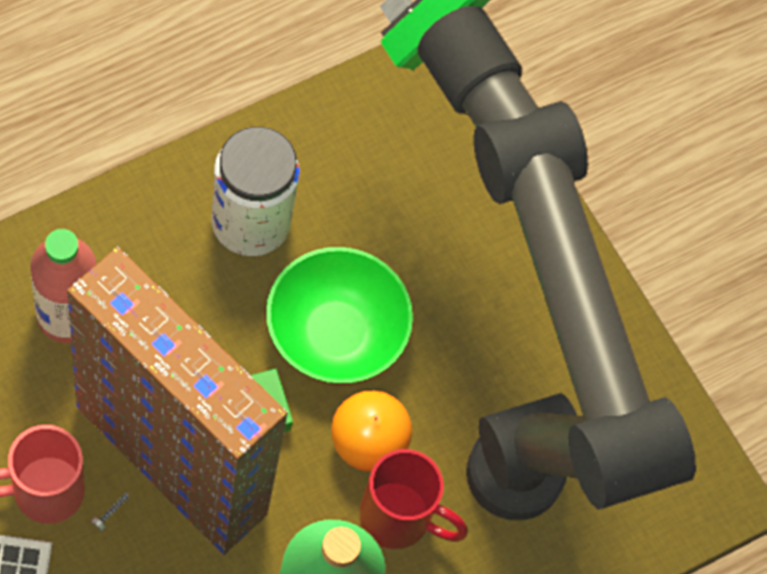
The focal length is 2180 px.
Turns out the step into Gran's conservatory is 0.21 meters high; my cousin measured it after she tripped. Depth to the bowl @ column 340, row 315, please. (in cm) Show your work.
Actual span: about 14.0 cm
Edges: (268, 314), (410, 314)
Span in the image = 410 - 268 = 142 px
Depth = focal length * actual span / span in the image = 2180 * 14.0 / 142 = 214.9 cm
